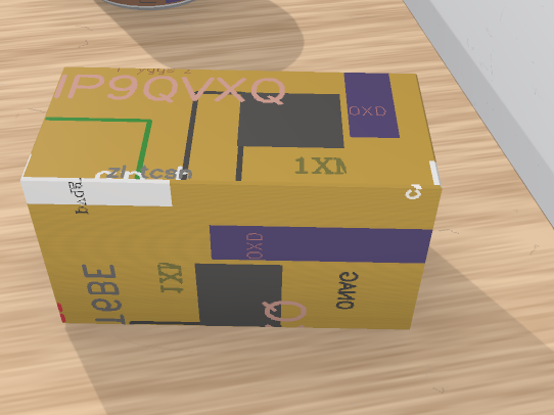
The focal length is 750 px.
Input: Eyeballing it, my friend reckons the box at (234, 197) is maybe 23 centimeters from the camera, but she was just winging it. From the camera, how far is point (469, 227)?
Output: 31.3 centimeters.
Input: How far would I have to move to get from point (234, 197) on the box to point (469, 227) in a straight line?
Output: 12.7 centimeters.
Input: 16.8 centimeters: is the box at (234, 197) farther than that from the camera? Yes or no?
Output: Yes.
